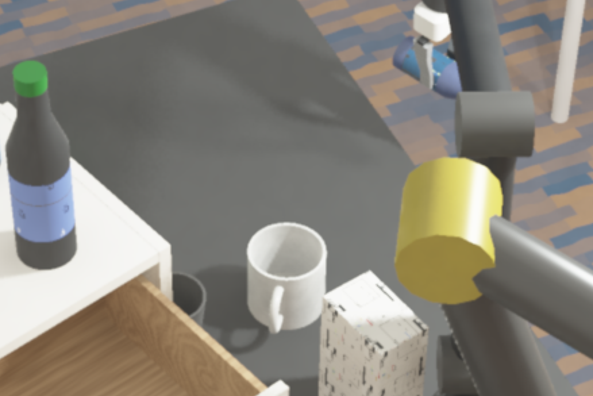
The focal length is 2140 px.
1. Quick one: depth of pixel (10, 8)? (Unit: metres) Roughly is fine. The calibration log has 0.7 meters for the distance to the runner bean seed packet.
roughly 3.8 meters
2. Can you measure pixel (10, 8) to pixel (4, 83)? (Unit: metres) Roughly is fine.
roughly 1.1 meters
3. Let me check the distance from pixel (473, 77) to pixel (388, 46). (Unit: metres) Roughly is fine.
roughly 1.6 meters
